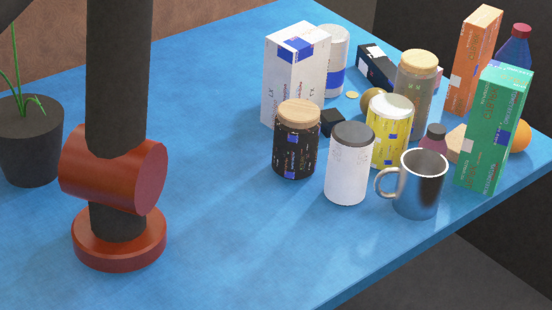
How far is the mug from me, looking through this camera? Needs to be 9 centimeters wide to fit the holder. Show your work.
Real size: about 10.0 cm
Edges: (377, 173), (442, 190)
Size in pixels = sqrt((442 - 377)^2 + (190 - 173)^2) = 67 px
Focal length: about 820 px
Depth = focal length * real size / size in pixels = 820 * 10.0 / 67 = 122.4 cm
